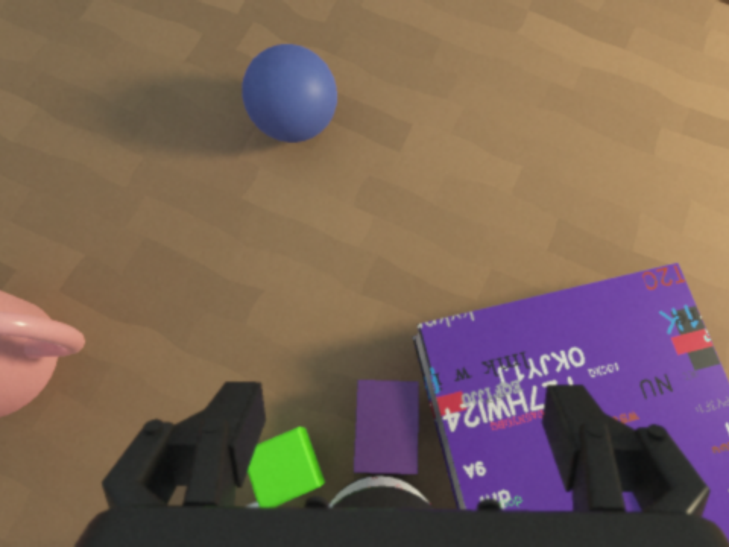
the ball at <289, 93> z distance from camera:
11.8 inches
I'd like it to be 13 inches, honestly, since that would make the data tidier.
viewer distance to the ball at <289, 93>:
11.8 inches
